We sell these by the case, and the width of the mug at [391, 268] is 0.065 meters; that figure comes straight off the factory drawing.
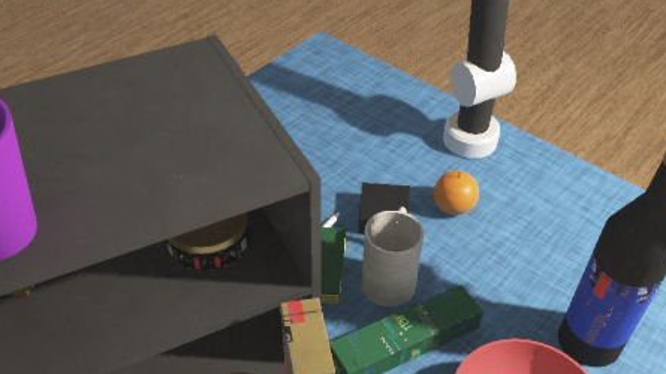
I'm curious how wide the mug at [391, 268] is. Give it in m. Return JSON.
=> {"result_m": 0.065}
